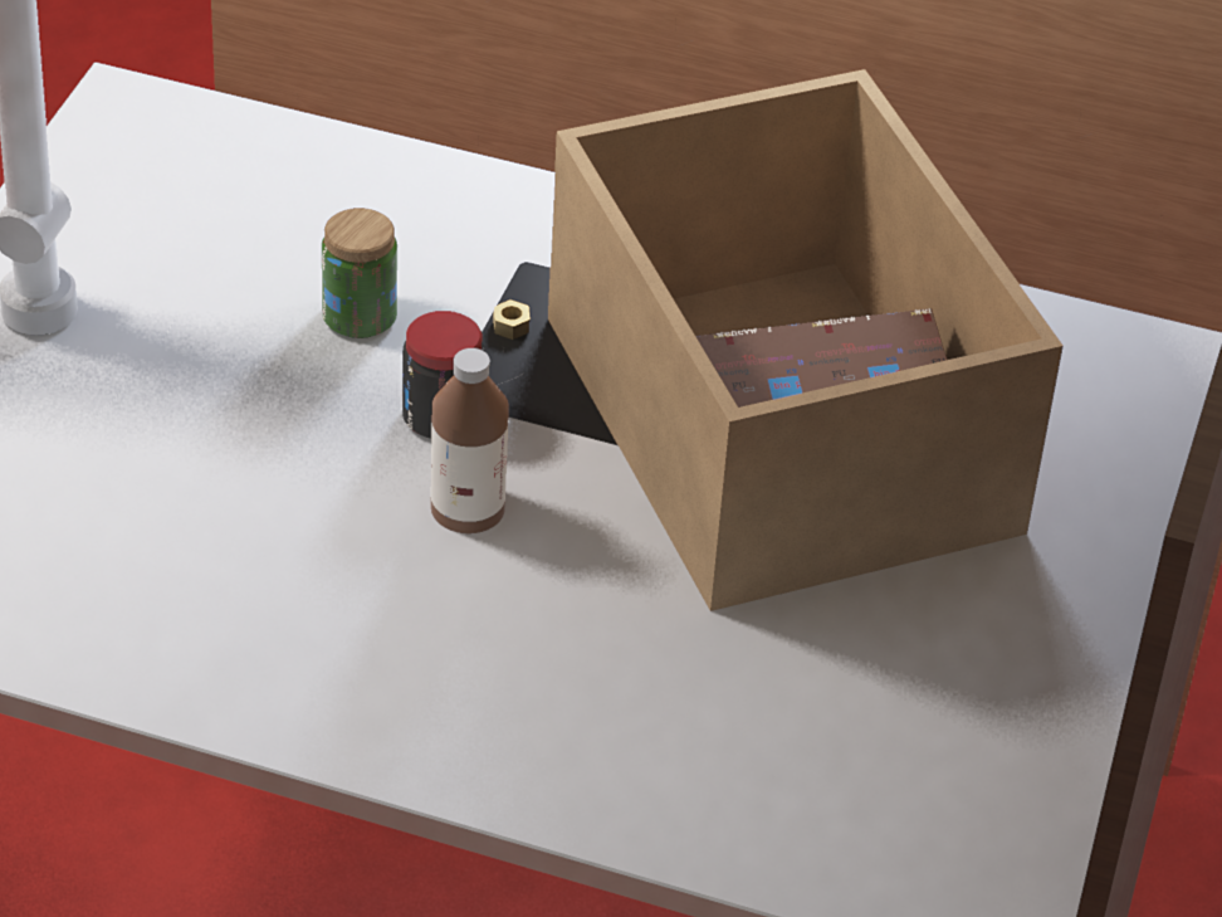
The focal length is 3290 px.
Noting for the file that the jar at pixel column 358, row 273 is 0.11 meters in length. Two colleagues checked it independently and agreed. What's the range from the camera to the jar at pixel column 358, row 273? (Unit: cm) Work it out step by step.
Physical size = 11.0 cm (your figure)
Edge pixels: (358, 208), (358, 337)
Size in pixels = 337 - 208 = 129 px
Distance from the camera = focal length * physical size / size in pixels = 3290 * 11.0 / 129 = 280.5 cm
